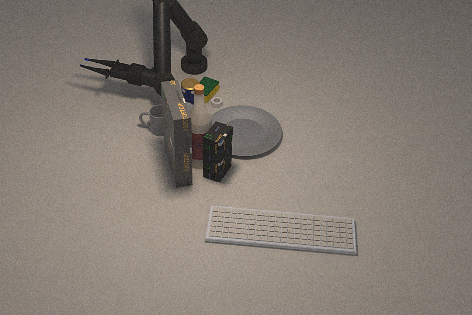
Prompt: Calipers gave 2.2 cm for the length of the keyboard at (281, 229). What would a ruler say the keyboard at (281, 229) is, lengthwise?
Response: About 43 cm, going by the photo. Is 2.2 cm a typo?

